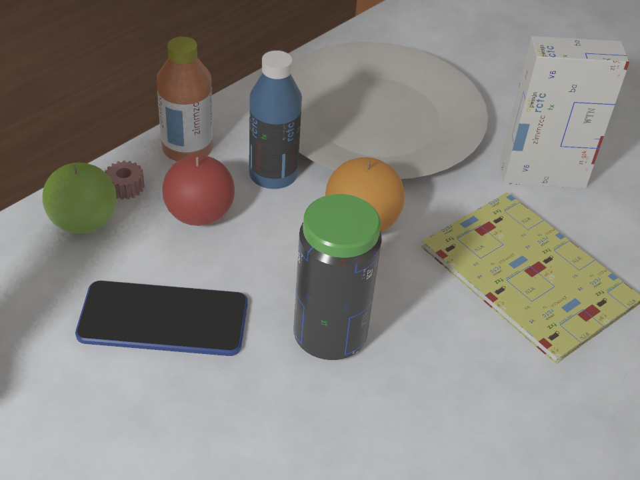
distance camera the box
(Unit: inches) 39.9 in
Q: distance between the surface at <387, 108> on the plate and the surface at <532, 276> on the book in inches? 11.8 in
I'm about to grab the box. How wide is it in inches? 3.9 in
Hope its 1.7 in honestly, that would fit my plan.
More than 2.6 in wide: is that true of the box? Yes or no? Yes
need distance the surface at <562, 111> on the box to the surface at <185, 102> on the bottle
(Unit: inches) 15.5 in
